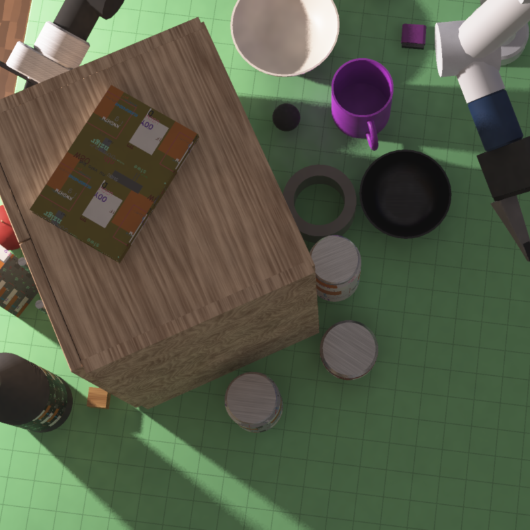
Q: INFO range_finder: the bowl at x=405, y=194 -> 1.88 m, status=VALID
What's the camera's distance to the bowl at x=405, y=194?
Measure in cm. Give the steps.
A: Depth ≈ 188.0 cm (as stated)
Answer: 188.0 cm
